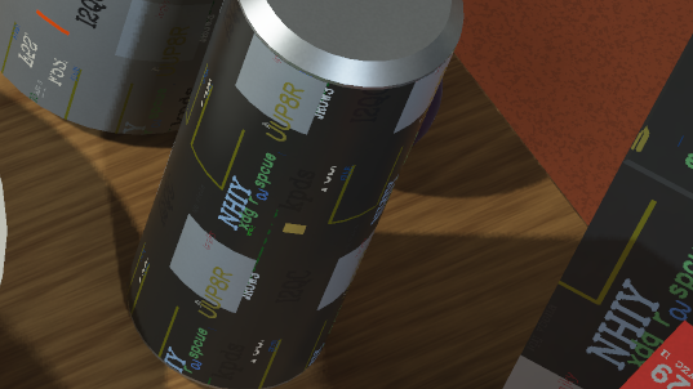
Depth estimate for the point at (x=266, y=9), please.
73.1 cm, roughly.

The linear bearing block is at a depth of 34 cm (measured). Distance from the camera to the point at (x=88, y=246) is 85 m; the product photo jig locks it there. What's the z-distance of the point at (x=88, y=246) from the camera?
Roughly 84.7 cm. The 85 m figure must have the wrong number or unit.

